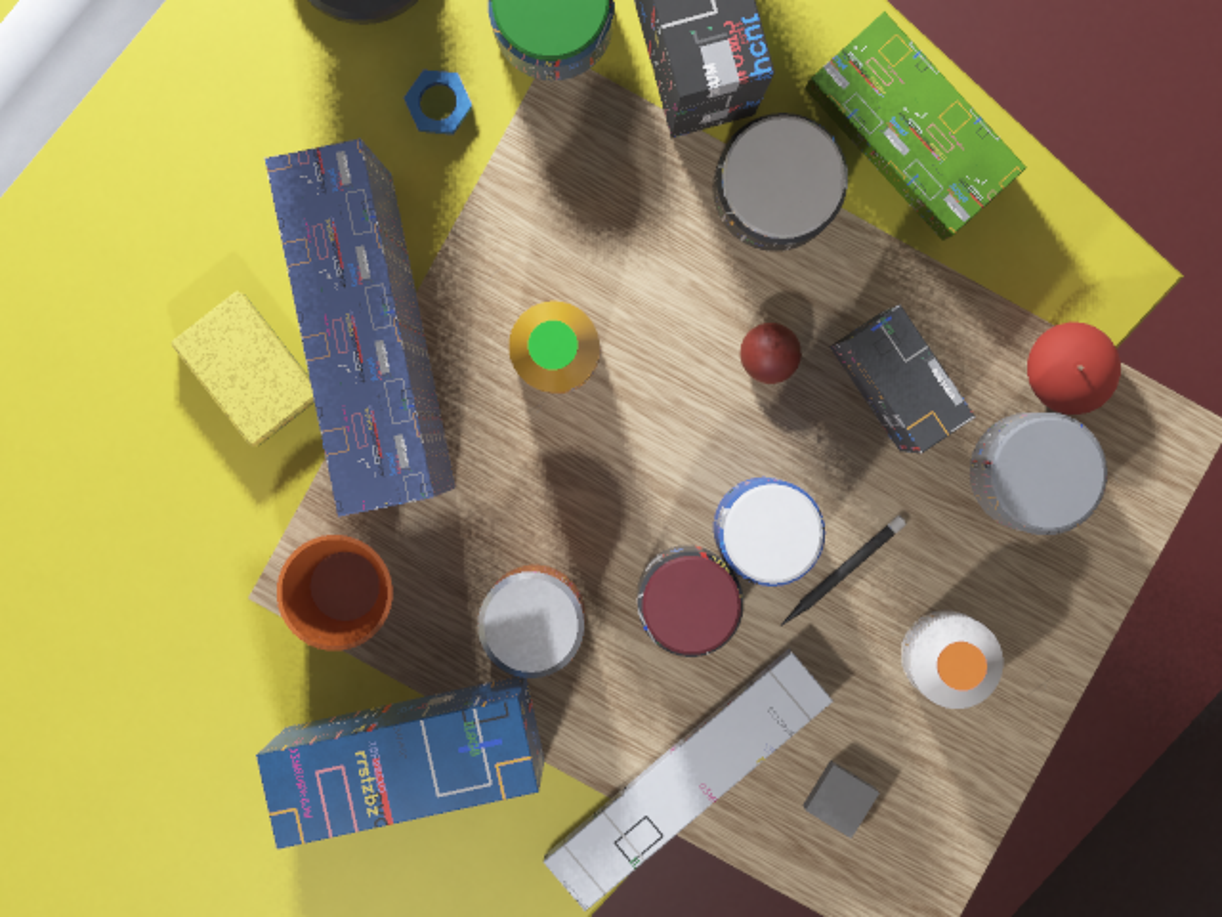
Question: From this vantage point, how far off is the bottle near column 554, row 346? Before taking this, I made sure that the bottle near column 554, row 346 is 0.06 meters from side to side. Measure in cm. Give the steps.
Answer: Real size = 6.0 cm (as stated)
Edge pixels: (508, 347), (598, 347)
Apparent size = 598 - 508 = 90 px
Focal length ≈ 3680 px
Depth = focal length × real size / apparent size = 3680 × 6.0 / 90 = 245.3 cm
